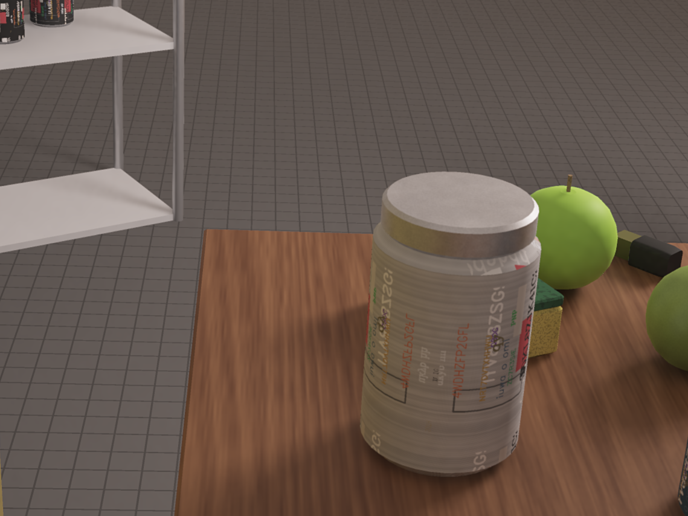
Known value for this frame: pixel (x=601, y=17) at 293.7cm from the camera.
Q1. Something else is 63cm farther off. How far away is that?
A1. 356.7cm

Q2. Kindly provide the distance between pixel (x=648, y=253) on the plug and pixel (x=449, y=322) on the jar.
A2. About 21.5cm

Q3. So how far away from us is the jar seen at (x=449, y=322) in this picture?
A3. About 45.1cm

